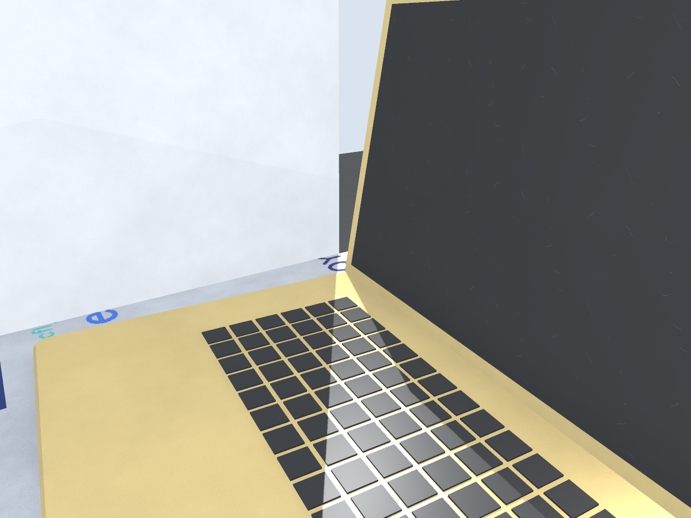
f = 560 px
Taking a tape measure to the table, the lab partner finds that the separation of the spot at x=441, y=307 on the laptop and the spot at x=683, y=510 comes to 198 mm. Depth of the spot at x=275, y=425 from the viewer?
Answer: 337 mm
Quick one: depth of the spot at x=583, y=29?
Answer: 311 mm
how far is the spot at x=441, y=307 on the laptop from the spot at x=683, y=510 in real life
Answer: 198 mm
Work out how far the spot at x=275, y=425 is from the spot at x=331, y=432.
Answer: 35 mm
